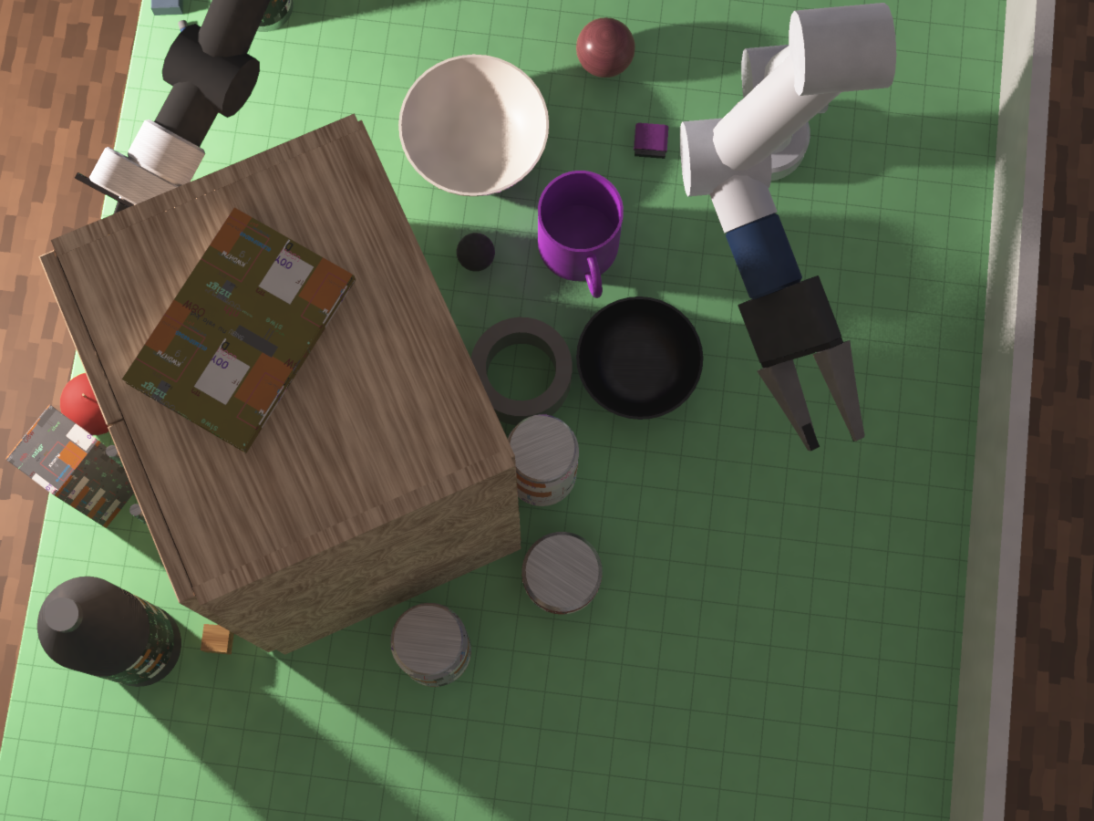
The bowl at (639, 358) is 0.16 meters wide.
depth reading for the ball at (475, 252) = 2.22 meters
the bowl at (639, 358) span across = 0.16 meters
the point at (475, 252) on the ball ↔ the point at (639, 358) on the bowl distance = 0.25 meters
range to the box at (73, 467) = 1.97 meters
